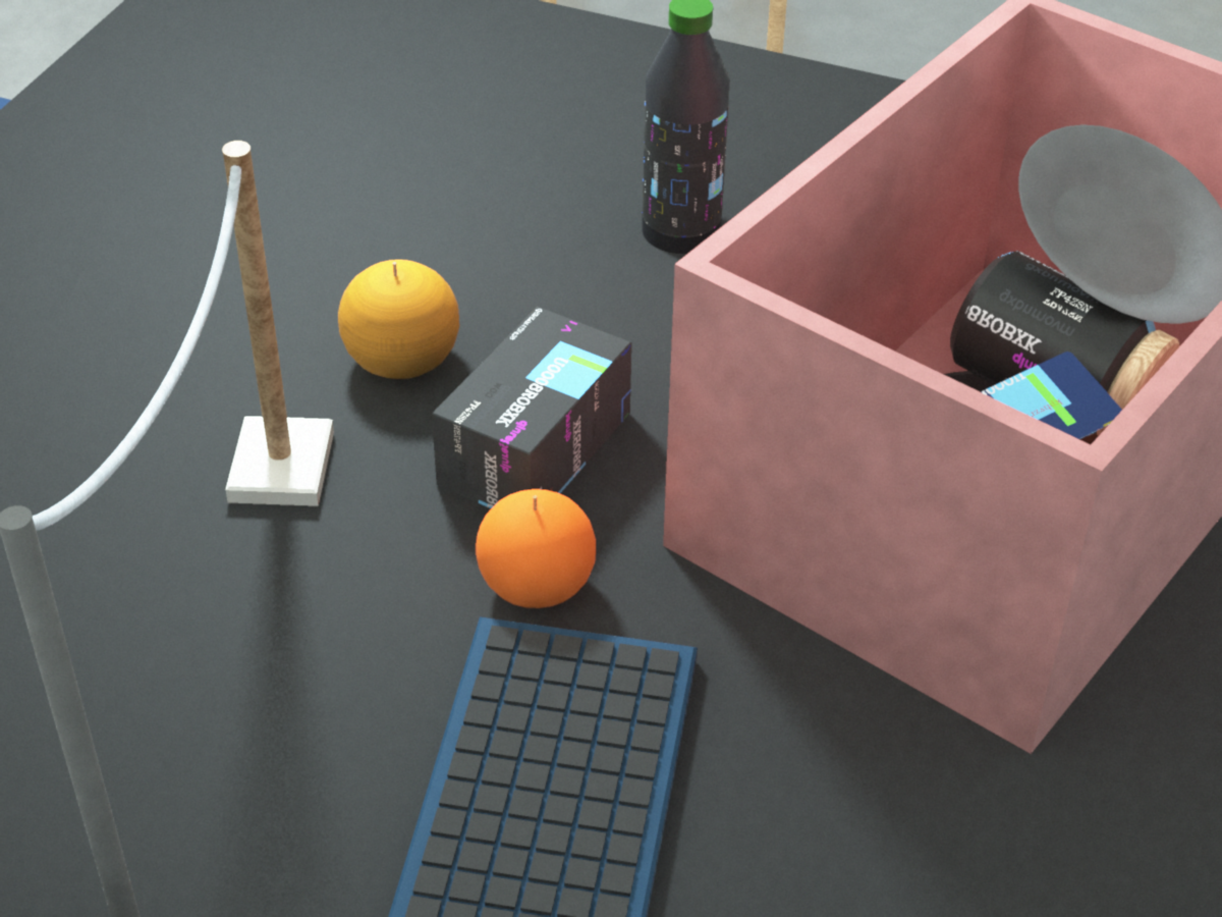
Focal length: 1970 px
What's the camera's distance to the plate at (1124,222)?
~1187 mm
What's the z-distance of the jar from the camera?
~1126 mm
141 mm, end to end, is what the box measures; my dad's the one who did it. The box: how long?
141 mm
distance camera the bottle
~1370 mm
